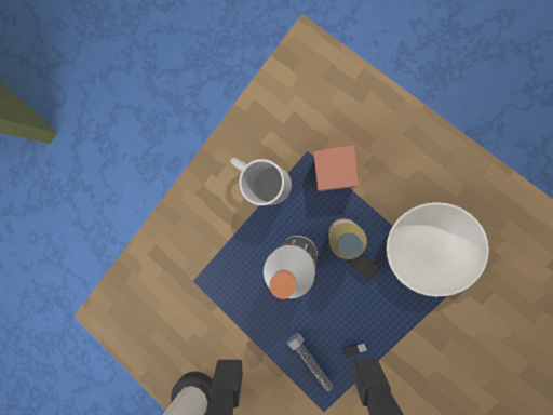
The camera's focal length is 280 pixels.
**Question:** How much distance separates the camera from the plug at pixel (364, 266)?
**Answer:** 45.6 centimeters

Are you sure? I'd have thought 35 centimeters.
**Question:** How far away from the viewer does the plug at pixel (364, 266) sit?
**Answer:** 45.6 centimeters

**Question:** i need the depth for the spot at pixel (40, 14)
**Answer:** 138.8 centimeters

